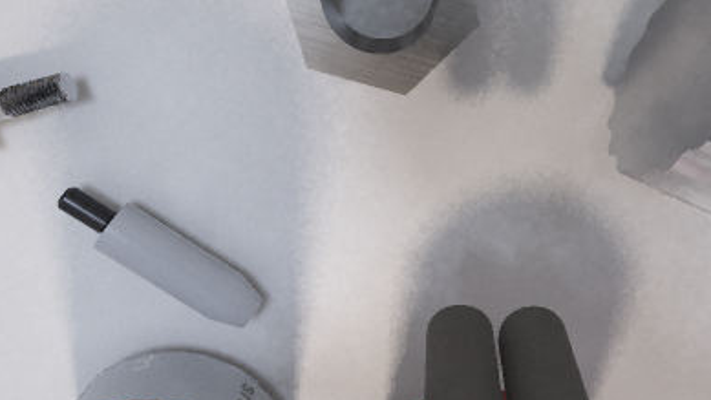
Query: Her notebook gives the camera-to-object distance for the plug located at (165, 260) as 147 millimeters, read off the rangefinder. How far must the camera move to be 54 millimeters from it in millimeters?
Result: It works out to 93 millimeters.
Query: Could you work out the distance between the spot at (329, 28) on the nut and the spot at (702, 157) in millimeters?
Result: I get 66 millimeters.
